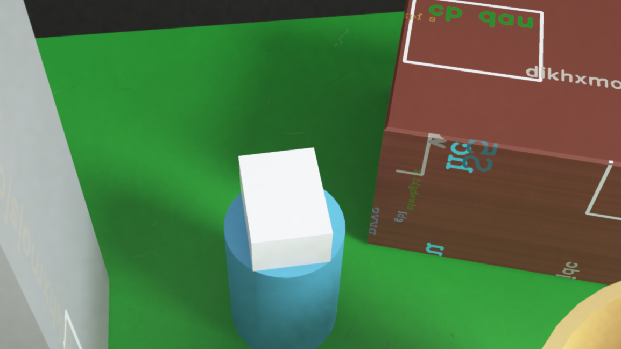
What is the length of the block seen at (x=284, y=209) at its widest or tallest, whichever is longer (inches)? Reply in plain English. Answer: Probably 1.2 inches.
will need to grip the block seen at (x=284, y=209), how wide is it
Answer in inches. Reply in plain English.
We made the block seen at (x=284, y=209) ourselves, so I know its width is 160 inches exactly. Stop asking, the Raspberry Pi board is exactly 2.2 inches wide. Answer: About 0.8 inches, going by the photo. Is 160 inches a typo?
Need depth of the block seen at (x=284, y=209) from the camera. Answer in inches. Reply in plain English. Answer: It's 8 inches away.
